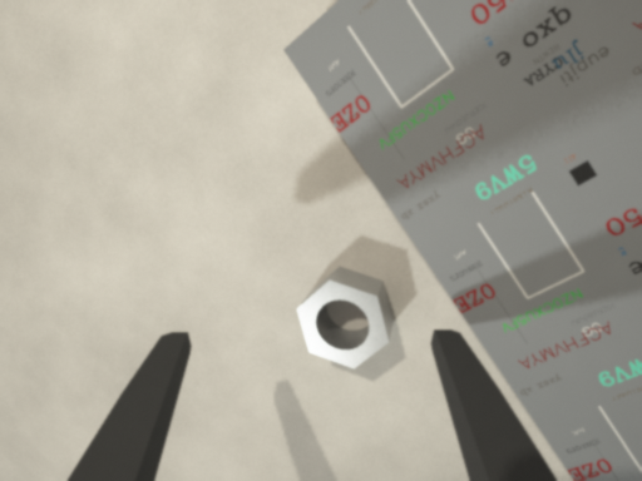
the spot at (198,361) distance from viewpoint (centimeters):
16.3
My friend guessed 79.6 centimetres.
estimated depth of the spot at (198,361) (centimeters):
16.3
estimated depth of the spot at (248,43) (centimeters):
12.7
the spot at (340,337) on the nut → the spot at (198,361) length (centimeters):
6.2
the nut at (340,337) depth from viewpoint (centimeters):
13.7
